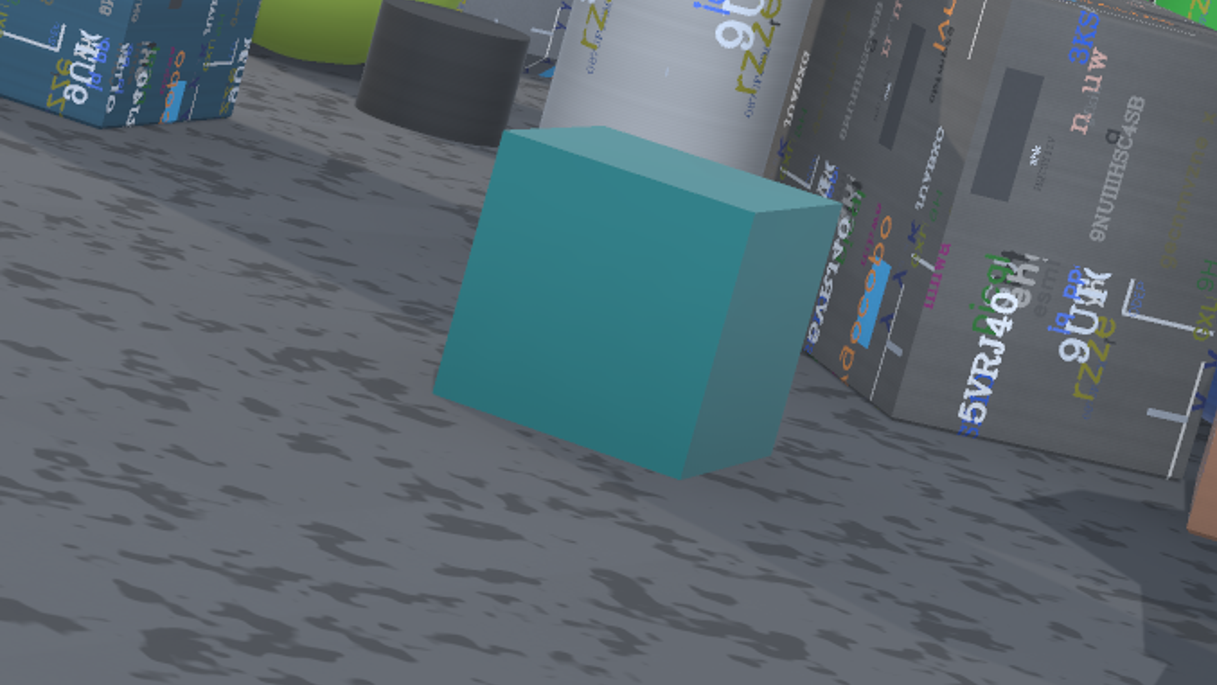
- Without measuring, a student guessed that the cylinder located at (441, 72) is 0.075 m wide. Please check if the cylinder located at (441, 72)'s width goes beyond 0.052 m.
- no
